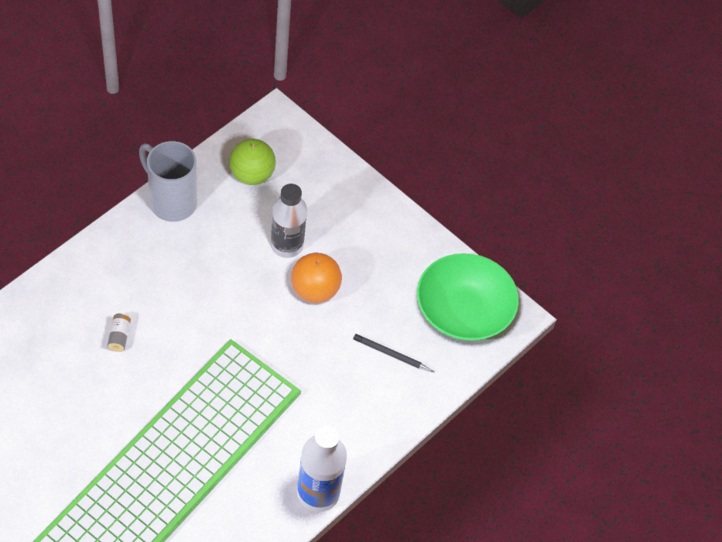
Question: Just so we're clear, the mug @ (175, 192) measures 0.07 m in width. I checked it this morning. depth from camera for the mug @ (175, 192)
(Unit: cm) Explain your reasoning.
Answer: Real size = 7.0 cm (as stated)
Opposite edges: (148, 184), (195, 178)
Size in the image = √((195 - 148)² + (184 - 178)²) = 47 px
Focal length ≈ 1400 px
Distance from the camera = focal length × real size / size in the image = 1400 × 7.0 / 47 = 208.5 cm
